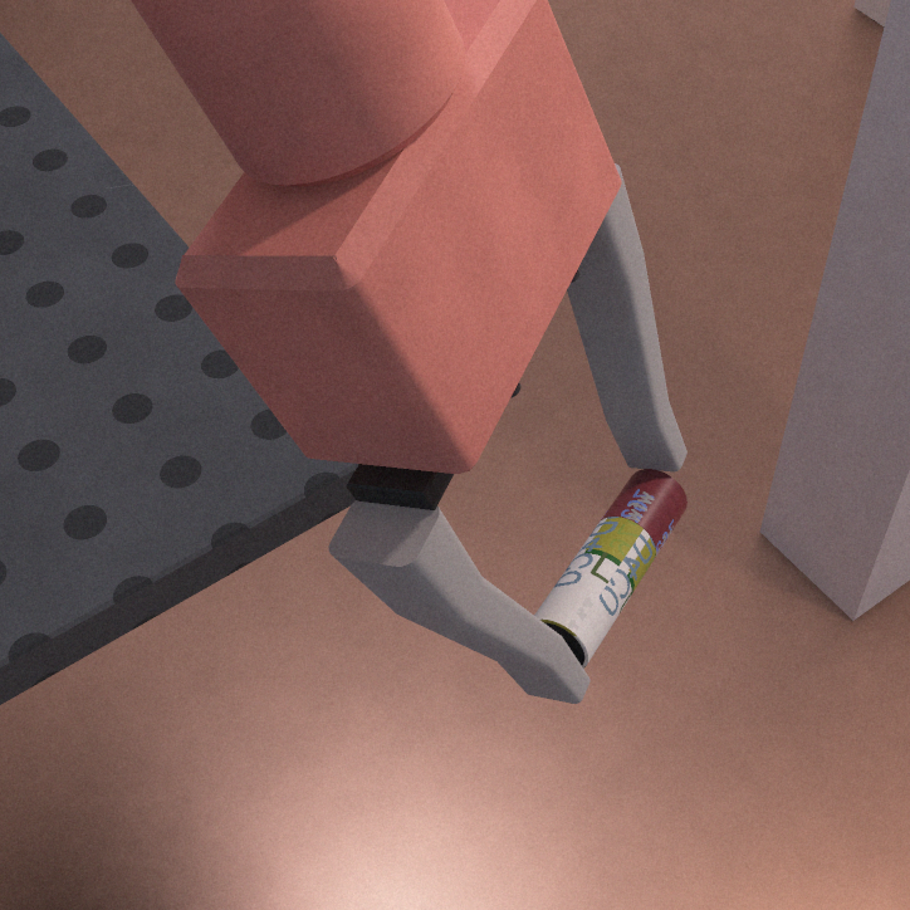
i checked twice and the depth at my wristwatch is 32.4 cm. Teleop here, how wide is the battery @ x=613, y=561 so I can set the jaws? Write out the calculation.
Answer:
Distance from the camera ≈ 36.4 cm
Edges: (584, 544), (639, 580)
Apparent size = √((639 − 584)² + (580 − 544)²) = 66 px
Focal length ≈ 1370 px
Actual size = distance from the camera × apparent size ÷ focal length = 36.4 × 66 ÷ 1370 = 1.8 cm
